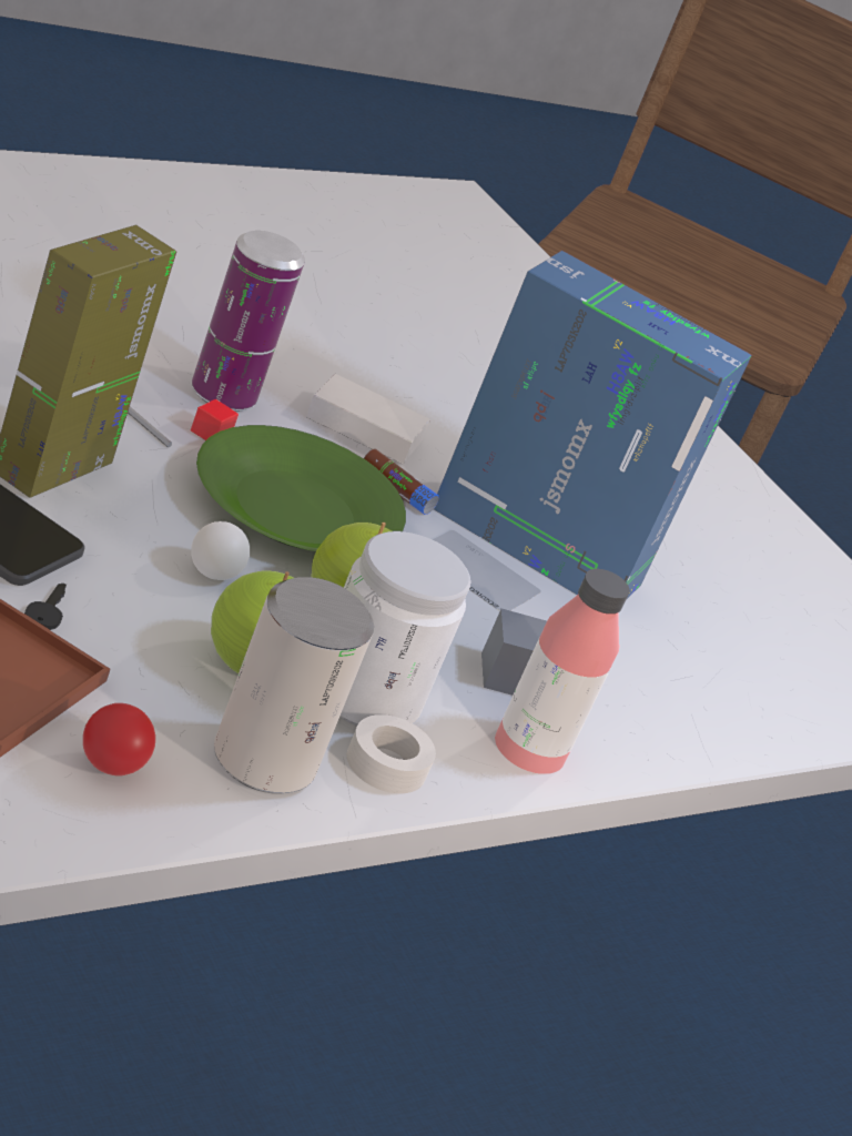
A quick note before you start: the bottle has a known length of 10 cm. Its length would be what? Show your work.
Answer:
Actual span ~ 10.0 cm, as given
No estimate is needed, so the answer is 10.0 cm.
